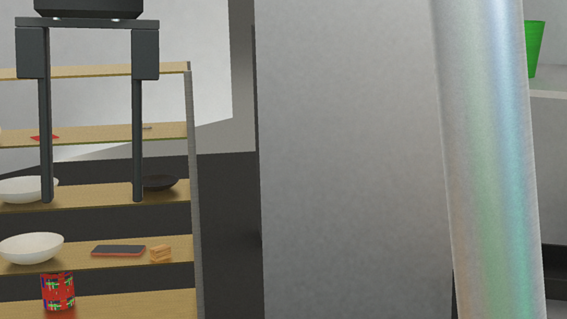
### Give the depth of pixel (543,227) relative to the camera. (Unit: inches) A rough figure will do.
52

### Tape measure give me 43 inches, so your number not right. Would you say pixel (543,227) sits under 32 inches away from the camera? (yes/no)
No

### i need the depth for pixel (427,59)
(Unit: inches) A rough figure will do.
35

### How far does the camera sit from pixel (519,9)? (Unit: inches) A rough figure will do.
11

